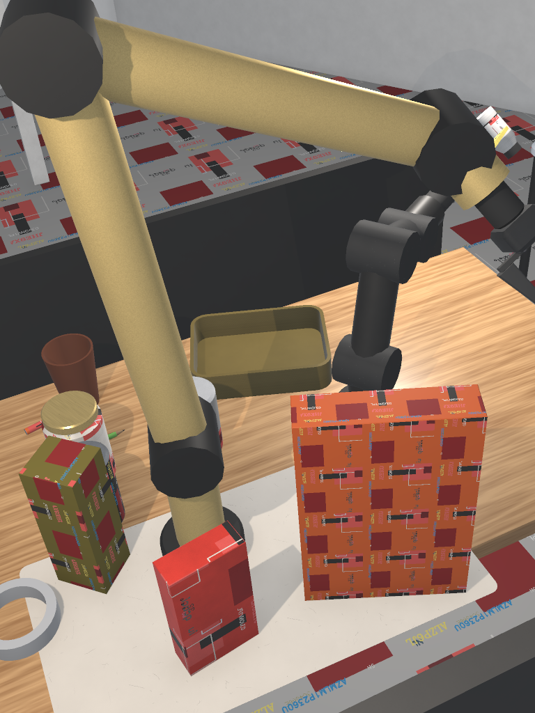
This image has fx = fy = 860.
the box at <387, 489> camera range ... 0.929 meters.
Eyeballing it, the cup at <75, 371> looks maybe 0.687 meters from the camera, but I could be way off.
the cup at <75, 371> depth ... 1.287 meters.
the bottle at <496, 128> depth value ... 1.463 meters.
